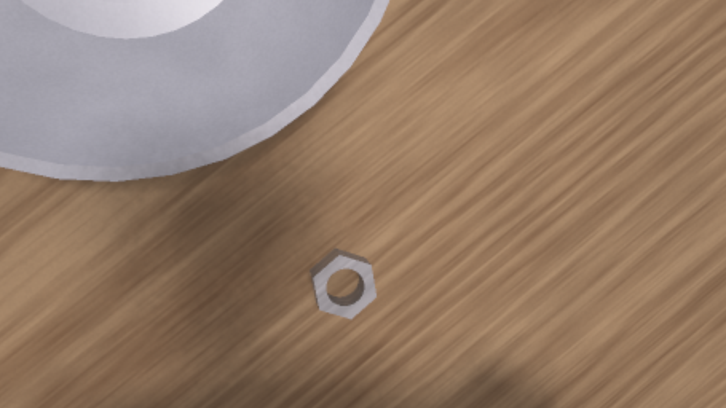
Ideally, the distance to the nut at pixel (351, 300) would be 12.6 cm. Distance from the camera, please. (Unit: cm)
Around 20.2 cm.
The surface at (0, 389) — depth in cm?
I'd estimate 19.4 cm.
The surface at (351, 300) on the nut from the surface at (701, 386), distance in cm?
Roughly 12.2 cm in a straight line.
